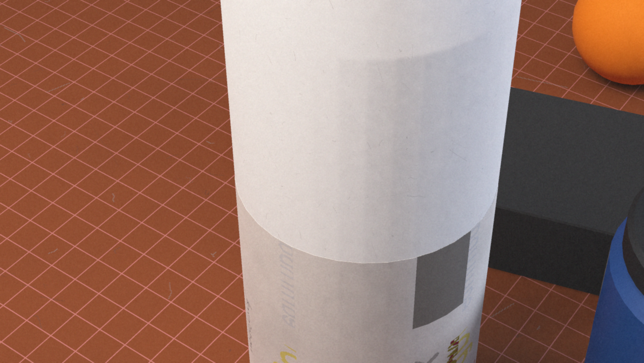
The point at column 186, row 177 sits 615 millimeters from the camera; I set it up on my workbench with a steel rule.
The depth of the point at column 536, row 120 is 581 millimeters.
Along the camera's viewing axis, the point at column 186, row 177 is 615 millimeters out.
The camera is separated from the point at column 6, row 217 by 594 millimeters.
